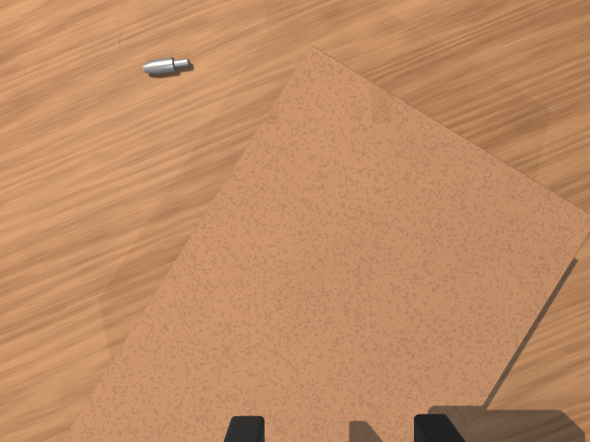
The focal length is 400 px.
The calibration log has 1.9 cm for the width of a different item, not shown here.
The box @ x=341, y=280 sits 21.5 cm from the camera.
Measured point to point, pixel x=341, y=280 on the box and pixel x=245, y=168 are 8 cm apart.
